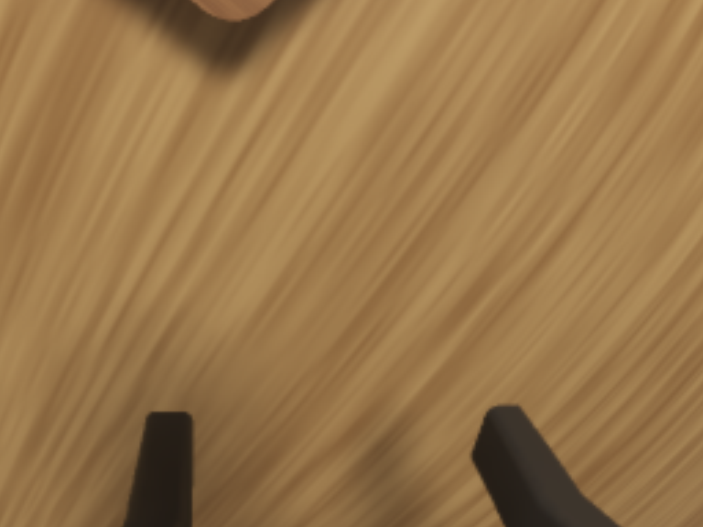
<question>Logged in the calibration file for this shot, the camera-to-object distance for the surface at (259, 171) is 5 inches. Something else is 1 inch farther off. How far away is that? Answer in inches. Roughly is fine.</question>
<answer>6 inches</answer>
